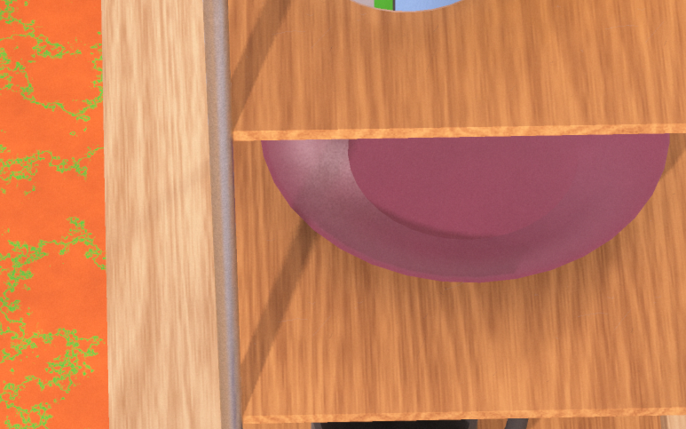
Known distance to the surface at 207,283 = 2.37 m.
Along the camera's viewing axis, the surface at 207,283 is 2.37 m out.
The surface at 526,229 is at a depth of 2.05 m.
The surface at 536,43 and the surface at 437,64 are 0.06 m apart.
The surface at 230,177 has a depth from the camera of 1.79 m.
